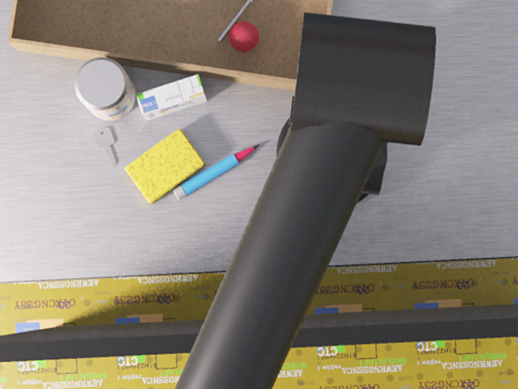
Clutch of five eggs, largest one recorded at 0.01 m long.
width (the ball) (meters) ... 0.04
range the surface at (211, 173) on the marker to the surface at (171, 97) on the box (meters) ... 0.12
